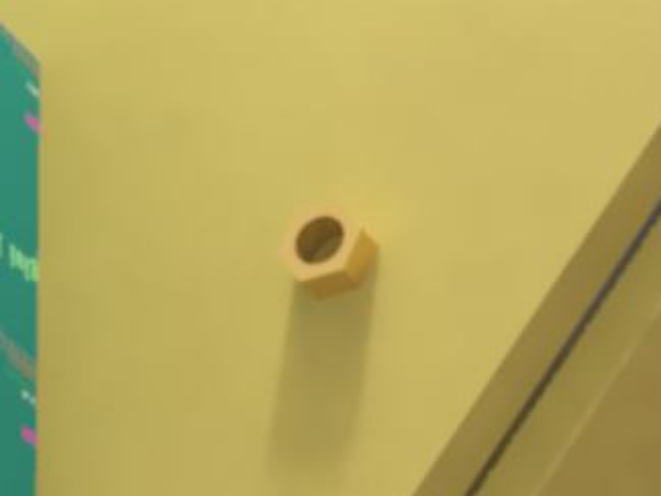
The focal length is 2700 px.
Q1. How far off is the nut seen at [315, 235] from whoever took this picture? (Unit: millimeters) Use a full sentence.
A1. Seen from the camera, the nut seen at [315, 235] lies at a depth of 534 millimeters.

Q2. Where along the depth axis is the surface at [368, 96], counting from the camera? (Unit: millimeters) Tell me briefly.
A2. The surface at [368, 96] sits 550 millimeters from the camera.

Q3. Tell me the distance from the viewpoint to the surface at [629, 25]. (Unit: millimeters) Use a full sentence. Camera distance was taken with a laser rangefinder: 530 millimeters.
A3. The distance between the lens and the surface at [629, 25] is 530 millimeters.

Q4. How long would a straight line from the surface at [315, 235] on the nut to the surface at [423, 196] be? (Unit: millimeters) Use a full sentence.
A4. The direct distance between the surface at [315, 235] on the nut and the surface at [423, 196] works out to 23 millimeters.

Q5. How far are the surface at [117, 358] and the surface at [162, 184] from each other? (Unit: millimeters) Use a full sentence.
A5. A straight line from the surface at [117, 358] to the surface at [162, 184] would be 40 millimeters long.

